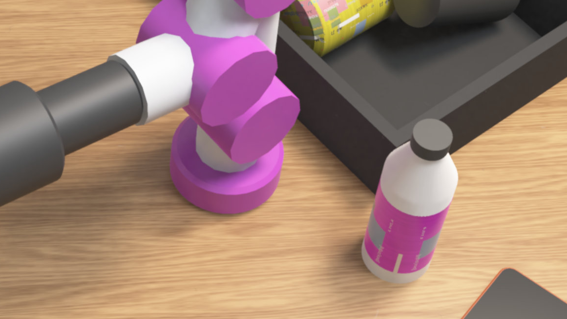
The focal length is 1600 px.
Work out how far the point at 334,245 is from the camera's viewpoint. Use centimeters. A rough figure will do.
132 cm
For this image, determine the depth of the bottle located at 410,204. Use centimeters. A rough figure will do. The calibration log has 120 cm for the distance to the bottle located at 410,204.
120 cm
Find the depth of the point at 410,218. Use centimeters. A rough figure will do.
121 cm
